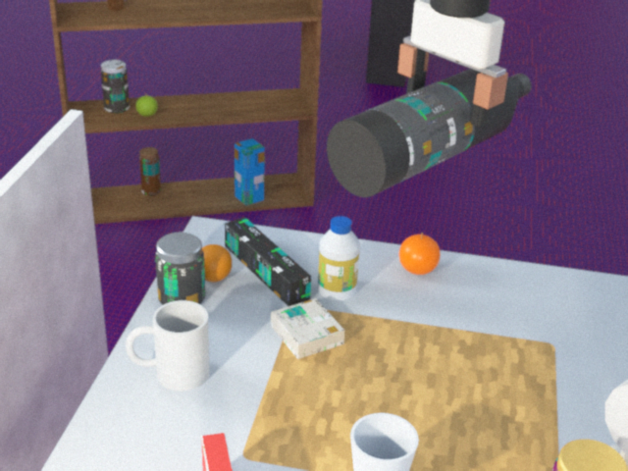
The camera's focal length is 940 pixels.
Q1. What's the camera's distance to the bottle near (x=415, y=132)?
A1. ~102.4 cm

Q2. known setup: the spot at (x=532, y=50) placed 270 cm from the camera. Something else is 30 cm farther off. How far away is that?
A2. 300 cm

